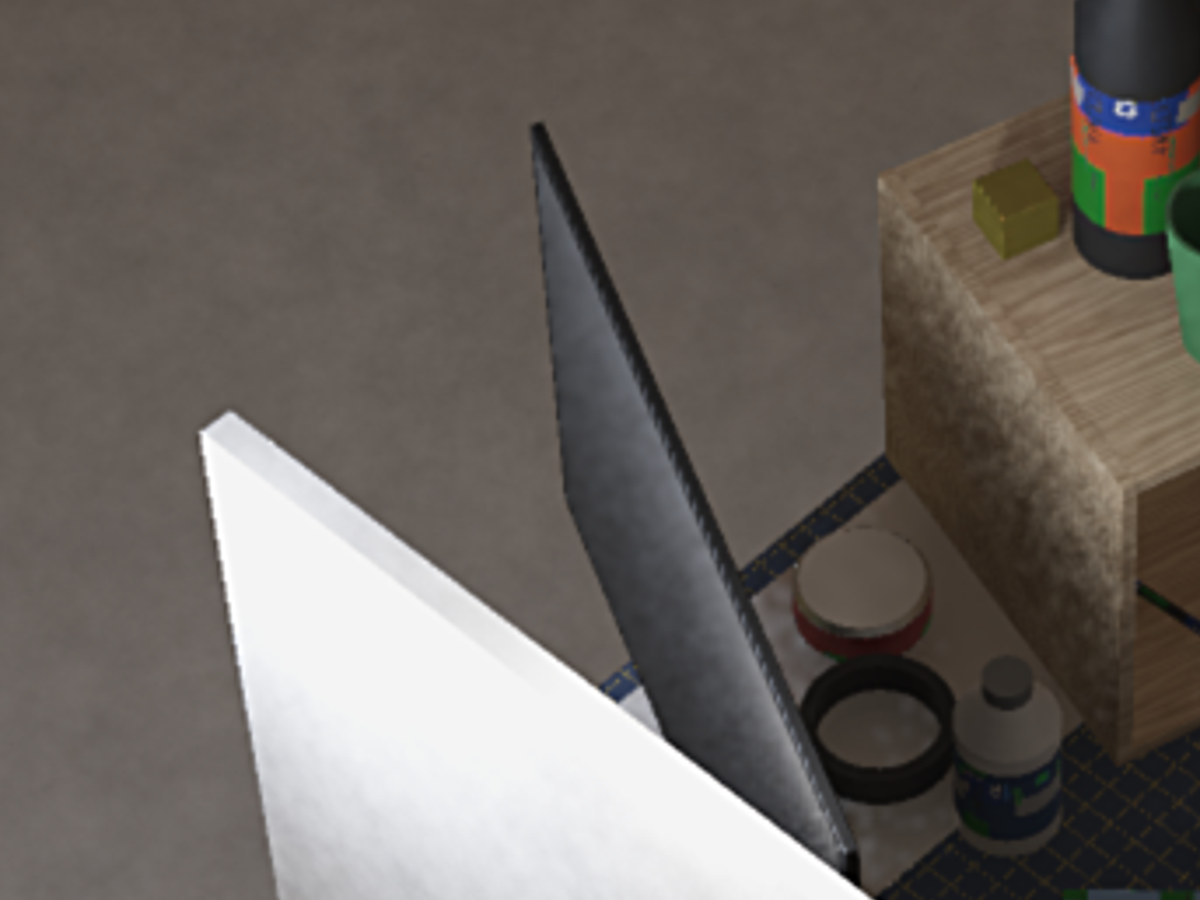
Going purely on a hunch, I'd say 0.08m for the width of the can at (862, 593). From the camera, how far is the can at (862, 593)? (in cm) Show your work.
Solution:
Actual span ≈ 8.2 cm
Edges: (796, 600), (931, 585)
Span in pixels = √((931 − 796)² + (600 − 585)²) = 136 px
Focal length ≈ 5930 px
Distance = focal length × actual span / span in pixels = 5930 × 8.2 / 136 = 357.5 cm
